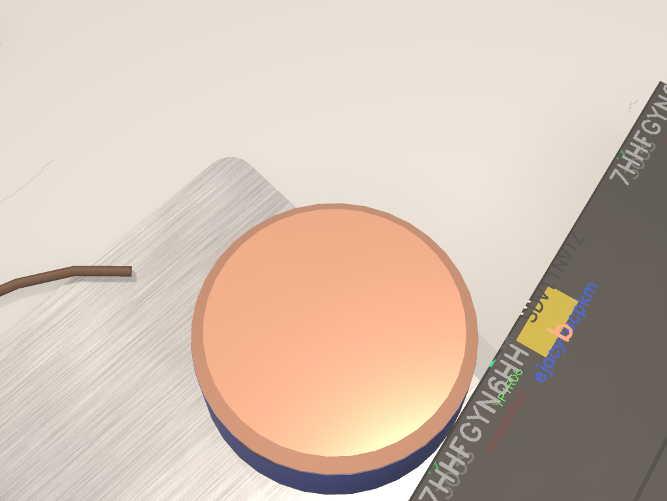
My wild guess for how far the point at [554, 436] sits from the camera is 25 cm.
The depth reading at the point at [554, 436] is 30.9 cm.
